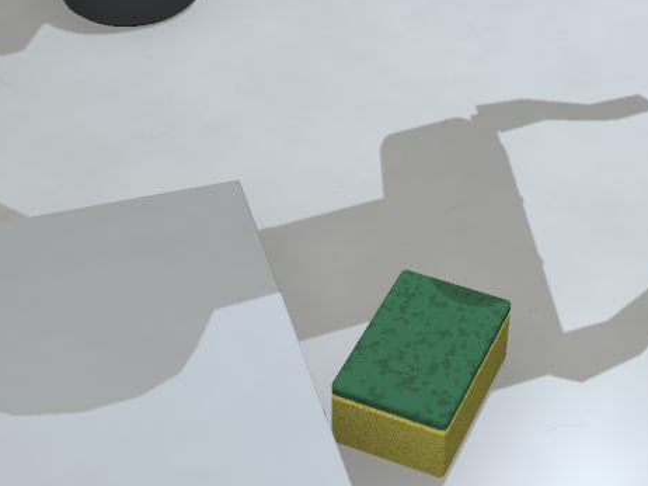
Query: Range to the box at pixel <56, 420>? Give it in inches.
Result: 28.9 inches
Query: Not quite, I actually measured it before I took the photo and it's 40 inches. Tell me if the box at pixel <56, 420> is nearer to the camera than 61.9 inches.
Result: Yes
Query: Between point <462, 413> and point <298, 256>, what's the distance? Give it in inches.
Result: 8.9 inches
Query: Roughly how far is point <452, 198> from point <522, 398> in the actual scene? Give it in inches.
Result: 8.6 inches
